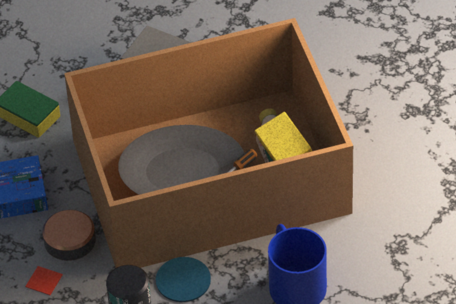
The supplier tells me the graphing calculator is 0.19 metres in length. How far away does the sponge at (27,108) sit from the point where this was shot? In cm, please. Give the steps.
True size ≈ 10.4 cm
Edges: (1, 95), (53, 123)
Apparent size = √((53 - 1)² + (123 - 95)²) = 59 px
Focal length ≈ 2120 px
Distance = focal length × true size / apparent size = 2120 × 10.4 / 59 = 373.7 cm
